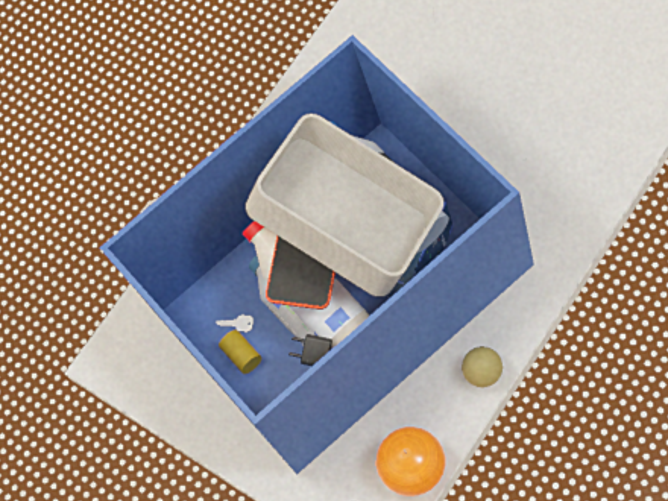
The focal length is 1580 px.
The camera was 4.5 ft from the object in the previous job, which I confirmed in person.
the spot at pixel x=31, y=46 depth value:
10.8 ft
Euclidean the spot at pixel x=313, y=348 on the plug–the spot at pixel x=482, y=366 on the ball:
0.7 ft
